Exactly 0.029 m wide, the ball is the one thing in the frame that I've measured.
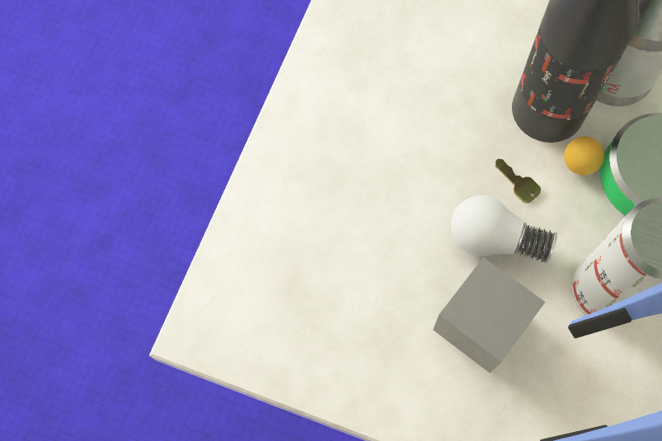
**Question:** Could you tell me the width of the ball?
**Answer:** 0.029 m

